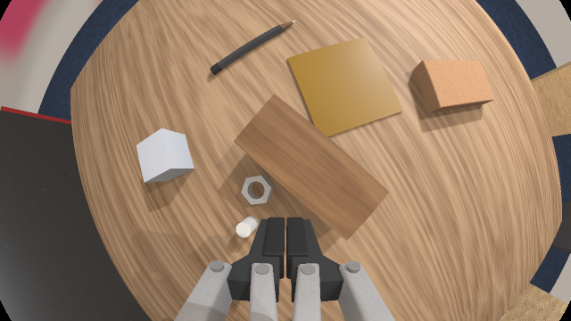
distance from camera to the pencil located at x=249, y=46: 19cm
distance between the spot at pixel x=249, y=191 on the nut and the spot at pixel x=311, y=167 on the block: 7cm
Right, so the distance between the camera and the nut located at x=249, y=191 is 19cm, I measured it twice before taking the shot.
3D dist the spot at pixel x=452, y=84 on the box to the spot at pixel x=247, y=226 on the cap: 26cm
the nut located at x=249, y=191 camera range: 19cm
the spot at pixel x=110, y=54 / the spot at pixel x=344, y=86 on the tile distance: 45cm
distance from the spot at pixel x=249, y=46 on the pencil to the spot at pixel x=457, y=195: 30cm
